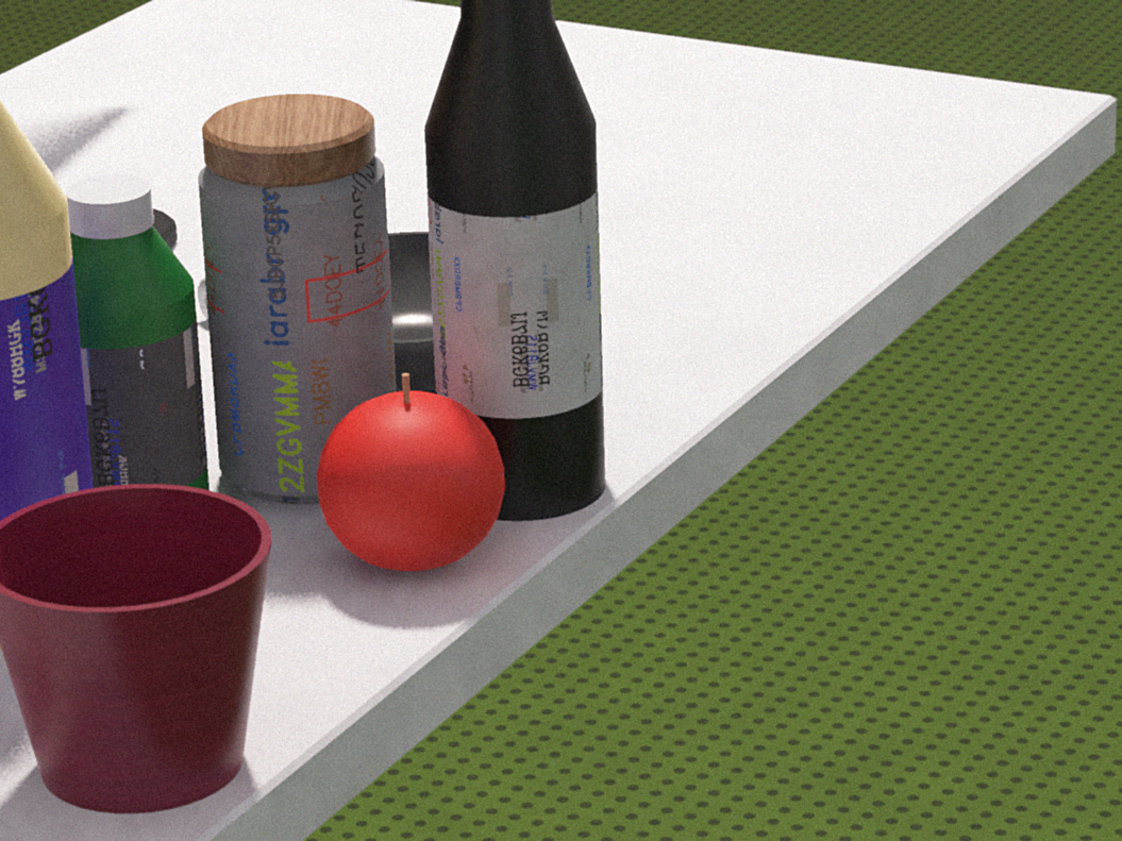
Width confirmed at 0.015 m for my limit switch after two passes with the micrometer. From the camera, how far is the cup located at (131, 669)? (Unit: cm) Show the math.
Real span ≈ 7.7 cm
Edges: (1, 649), (256, 649)
Apparent span = 256 - 1 = 255 px
Focal length ≈ 3710 px
Depth = focal length × real span / apparent span = 3710 × 7.7 / 255 = 112.0 cm
